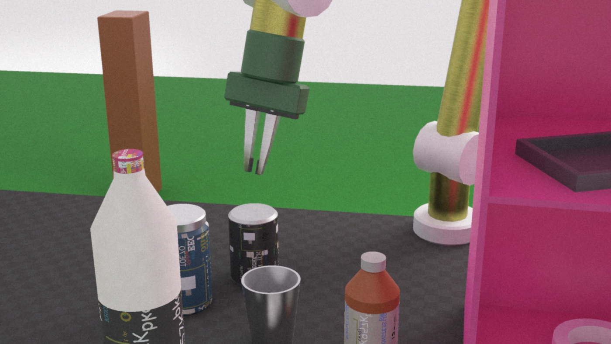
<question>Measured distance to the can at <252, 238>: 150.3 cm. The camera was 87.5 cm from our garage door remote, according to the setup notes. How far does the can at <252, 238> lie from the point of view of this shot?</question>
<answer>150.3 cm</answer>
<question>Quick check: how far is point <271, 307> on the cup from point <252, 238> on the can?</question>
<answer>around 25.9 cm</answer>
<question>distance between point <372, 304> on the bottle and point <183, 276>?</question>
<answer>around 38.7 cm</answer>
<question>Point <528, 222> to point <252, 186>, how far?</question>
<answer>around 357.2 cm</answer>
